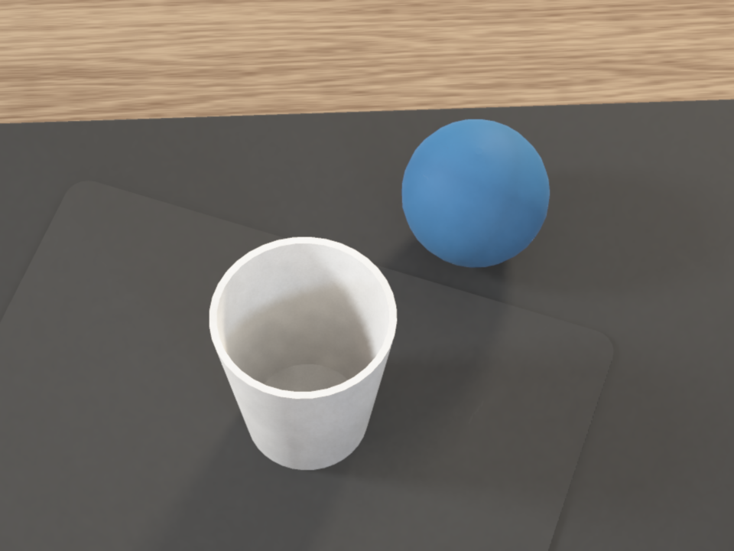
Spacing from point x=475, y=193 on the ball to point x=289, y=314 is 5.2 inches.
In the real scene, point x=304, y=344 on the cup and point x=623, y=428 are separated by 7.8 inches, point to point.
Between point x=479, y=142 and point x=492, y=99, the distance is 60 inches.
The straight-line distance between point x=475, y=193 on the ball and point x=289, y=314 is 5.2 inches.
